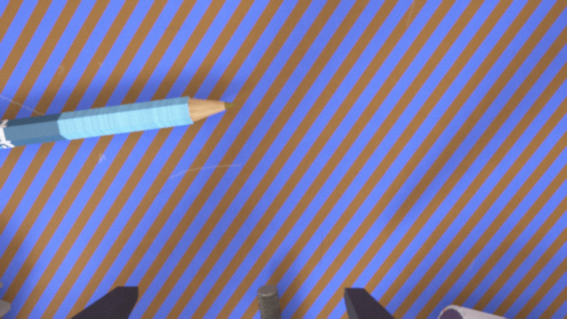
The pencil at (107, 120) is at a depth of 0.136 m.
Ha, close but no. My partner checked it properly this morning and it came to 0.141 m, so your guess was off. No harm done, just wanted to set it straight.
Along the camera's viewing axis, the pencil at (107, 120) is 0.141 m out.
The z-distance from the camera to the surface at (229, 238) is 0.159 m.
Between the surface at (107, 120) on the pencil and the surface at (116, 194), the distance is 0.03 m.
